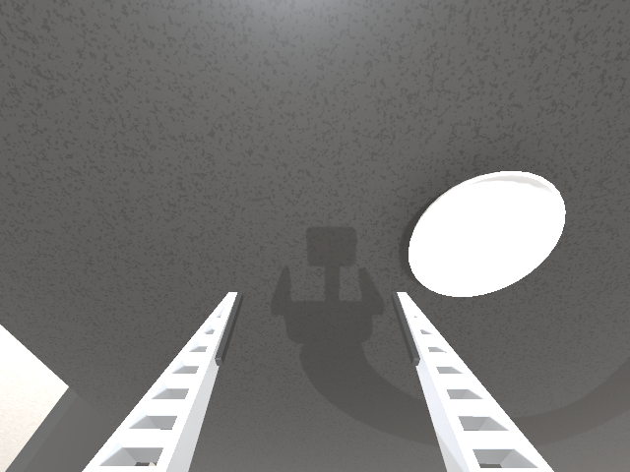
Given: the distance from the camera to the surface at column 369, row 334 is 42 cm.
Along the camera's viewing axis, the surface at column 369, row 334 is 42 cm out.
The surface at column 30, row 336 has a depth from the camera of 41 cm.
